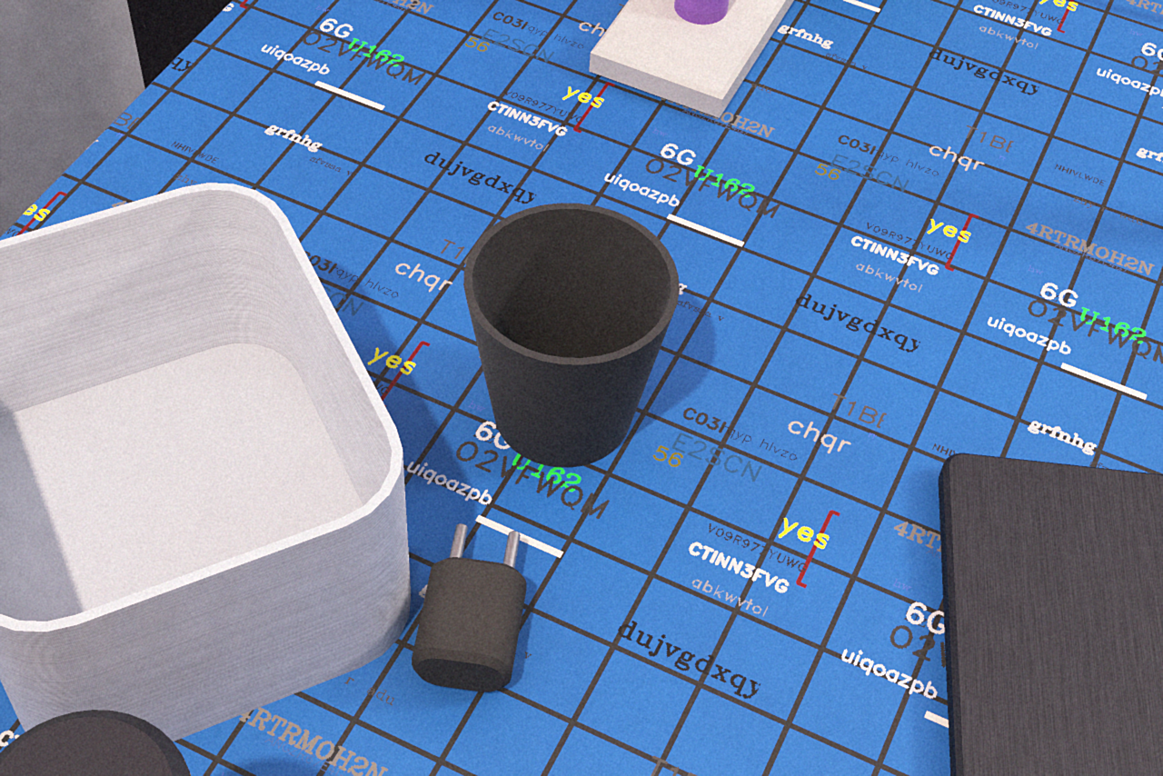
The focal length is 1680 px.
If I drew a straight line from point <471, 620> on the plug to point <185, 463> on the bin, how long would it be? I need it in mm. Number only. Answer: 134
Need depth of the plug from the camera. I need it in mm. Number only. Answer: 563
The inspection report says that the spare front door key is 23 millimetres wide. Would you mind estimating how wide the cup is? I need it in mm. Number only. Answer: 70
